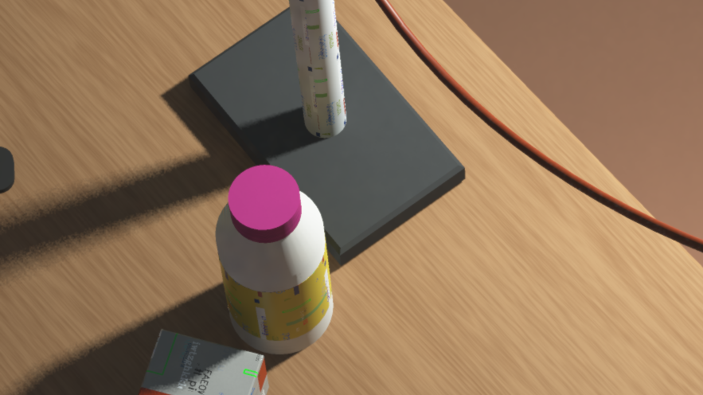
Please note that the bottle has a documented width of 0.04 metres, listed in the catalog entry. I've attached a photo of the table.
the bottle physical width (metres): 0.04
